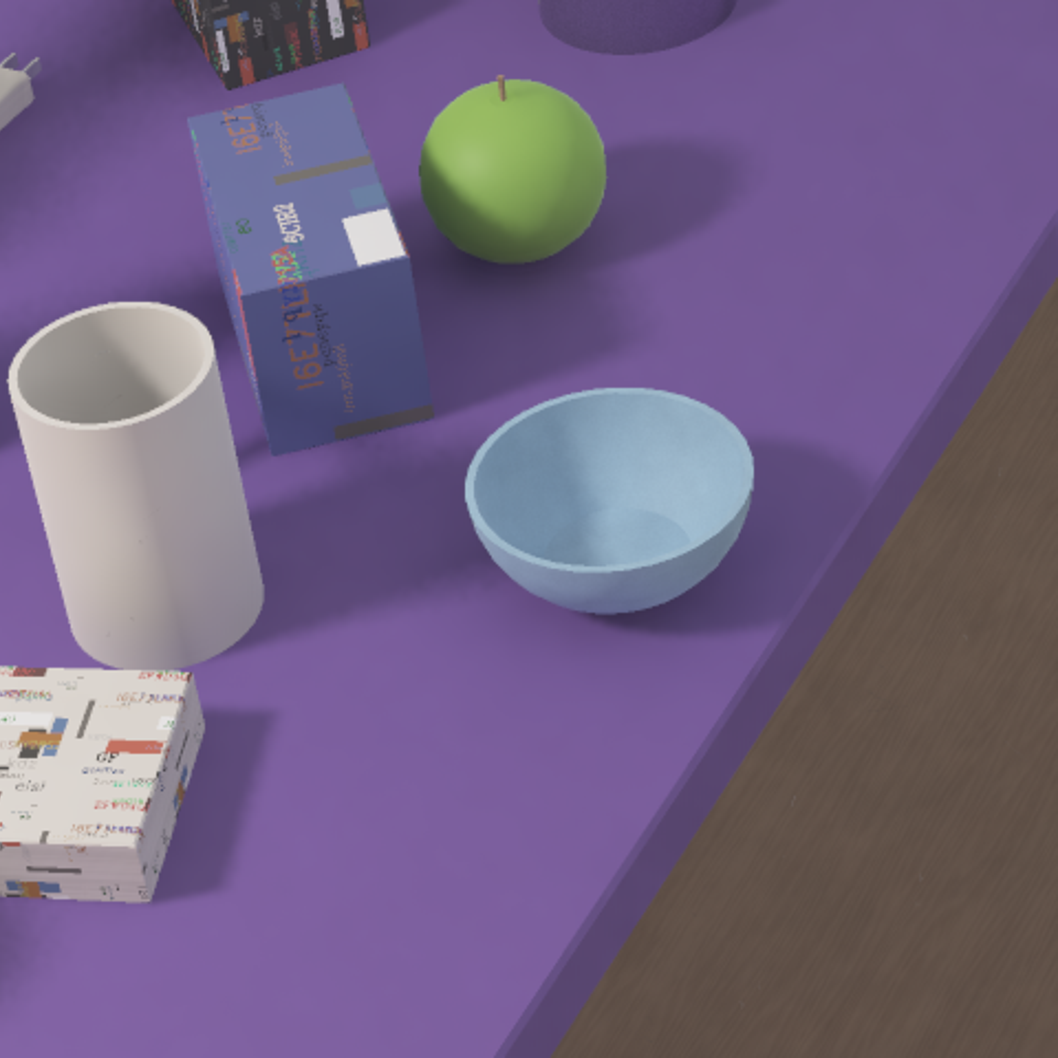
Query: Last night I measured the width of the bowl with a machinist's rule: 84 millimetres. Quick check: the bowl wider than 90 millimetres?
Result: no
